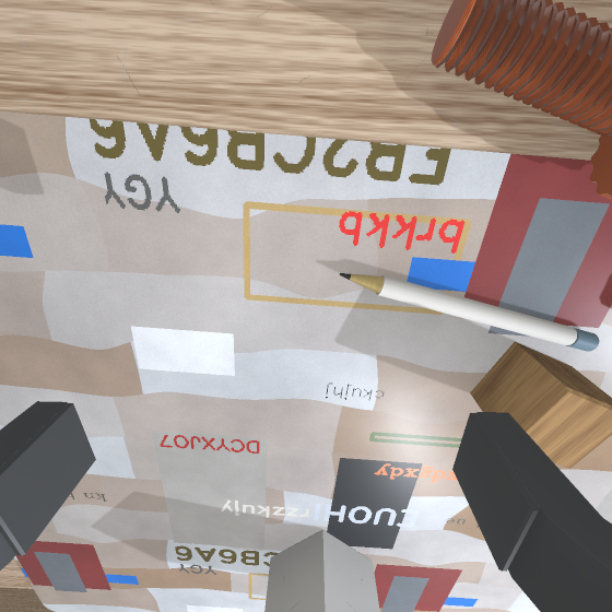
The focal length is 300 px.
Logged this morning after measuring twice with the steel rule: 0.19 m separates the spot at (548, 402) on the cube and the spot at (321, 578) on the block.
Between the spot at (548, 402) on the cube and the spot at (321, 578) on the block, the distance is 0.19 m.
